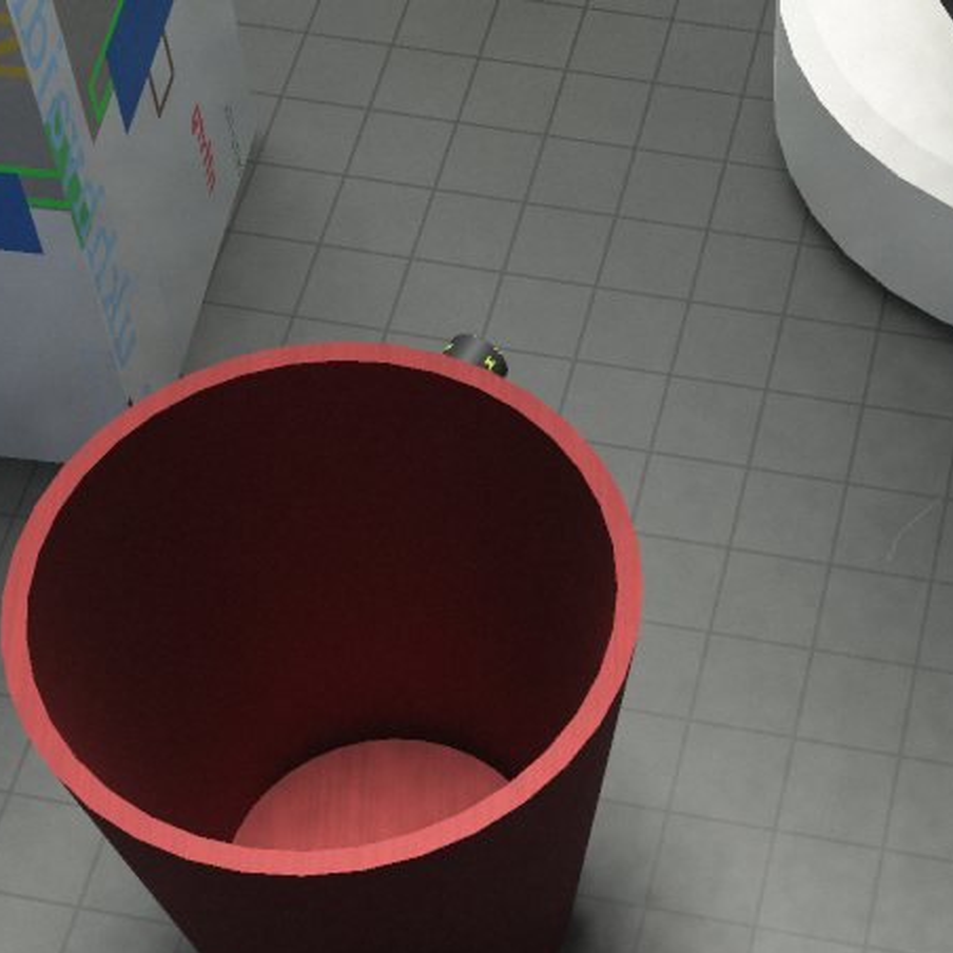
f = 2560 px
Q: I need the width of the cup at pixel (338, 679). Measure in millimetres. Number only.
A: 74
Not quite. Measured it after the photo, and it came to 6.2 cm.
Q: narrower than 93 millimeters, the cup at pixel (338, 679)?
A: Yes.
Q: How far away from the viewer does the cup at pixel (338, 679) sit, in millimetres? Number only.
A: 309
